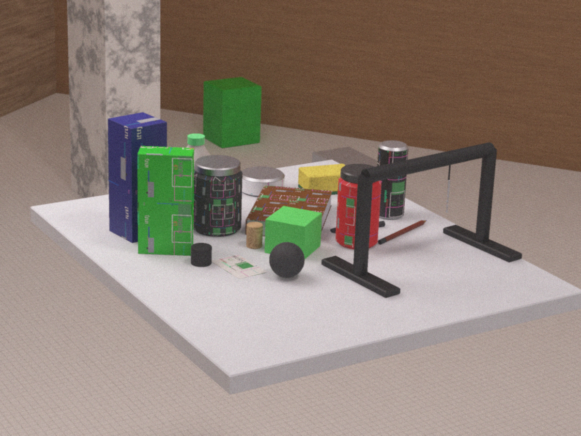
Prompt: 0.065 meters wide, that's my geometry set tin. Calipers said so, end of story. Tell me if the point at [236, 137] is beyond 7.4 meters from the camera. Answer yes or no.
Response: no

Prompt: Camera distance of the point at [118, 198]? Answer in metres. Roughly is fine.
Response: 2.3 meters

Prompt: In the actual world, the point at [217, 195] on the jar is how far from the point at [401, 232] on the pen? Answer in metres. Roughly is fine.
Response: 0.3 meters

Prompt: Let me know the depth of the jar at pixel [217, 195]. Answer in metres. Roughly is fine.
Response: 2.3 meters

